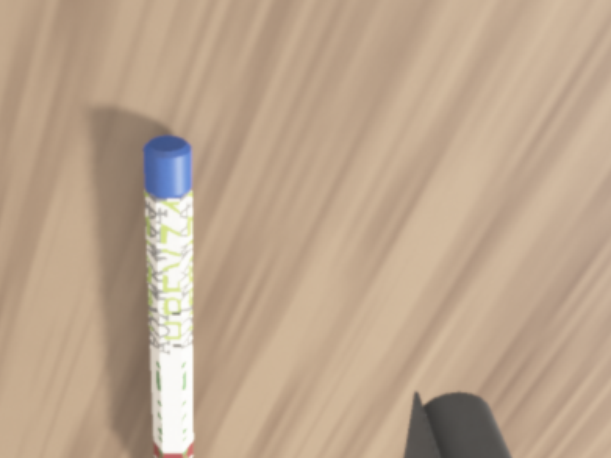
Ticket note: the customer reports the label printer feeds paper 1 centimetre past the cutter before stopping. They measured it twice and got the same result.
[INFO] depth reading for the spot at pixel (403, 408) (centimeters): 22
